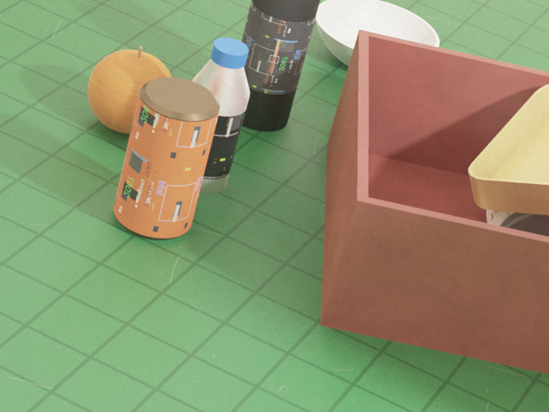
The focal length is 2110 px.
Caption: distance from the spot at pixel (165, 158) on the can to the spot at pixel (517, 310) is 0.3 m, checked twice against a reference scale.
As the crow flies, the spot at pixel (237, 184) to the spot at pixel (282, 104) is 0.1 m.
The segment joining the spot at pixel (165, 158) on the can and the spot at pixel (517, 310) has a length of 0.3 m.
